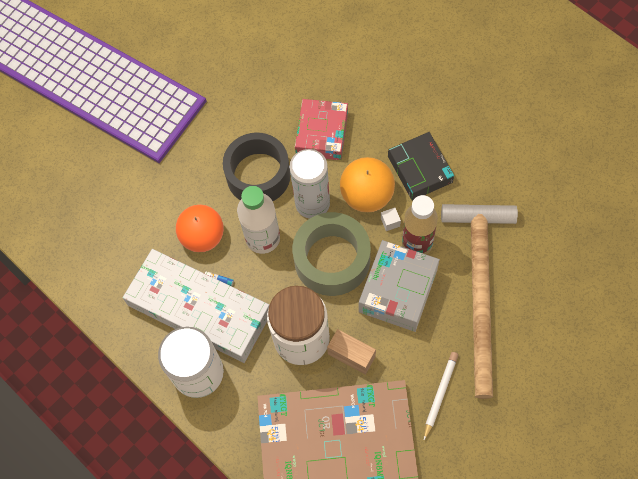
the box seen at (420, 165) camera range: 1.45 meters
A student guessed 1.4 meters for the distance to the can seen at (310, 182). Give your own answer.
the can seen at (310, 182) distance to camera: 1.34 meters
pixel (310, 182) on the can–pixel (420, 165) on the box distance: 0.21 meters
